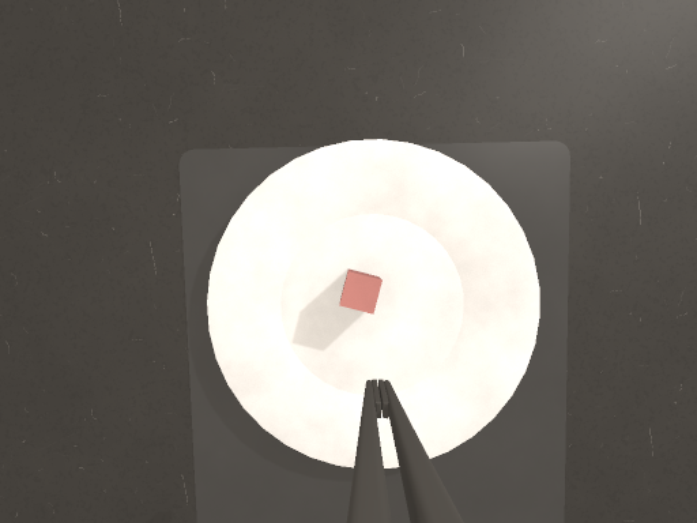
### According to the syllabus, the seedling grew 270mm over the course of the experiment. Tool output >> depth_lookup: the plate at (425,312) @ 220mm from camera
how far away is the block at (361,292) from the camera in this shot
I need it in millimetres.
193mm

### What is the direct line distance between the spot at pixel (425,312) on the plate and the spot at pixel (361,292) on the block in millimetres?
63mm

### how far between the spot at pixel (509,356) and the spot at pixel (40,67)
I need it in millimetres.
445mm

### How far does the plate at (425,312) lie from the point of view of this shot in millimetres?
220mm

